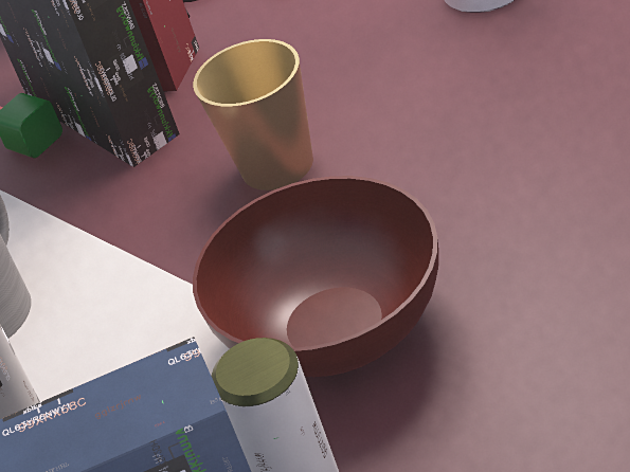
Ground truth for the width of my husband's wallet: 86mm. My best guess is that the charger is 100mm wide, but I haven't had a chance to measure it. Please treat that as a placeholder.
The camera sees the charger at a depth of 1332mm.
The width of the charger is 57mm.
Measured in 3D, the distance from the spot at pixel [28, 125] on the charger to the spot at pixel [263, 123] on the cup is 265mm.
